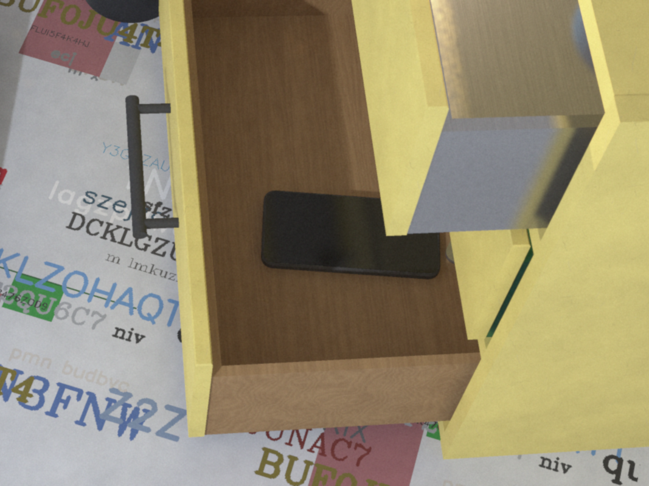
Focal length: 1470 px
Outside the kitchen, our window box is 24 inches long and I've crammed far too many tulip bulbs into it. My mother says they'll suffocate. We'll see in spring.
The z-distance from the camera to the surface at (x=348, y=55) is 51 inches.
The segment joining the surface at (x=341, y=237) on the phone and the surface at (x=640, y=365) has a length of 11 inches.
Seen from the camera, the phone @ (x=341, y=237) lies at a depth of 47 inches.
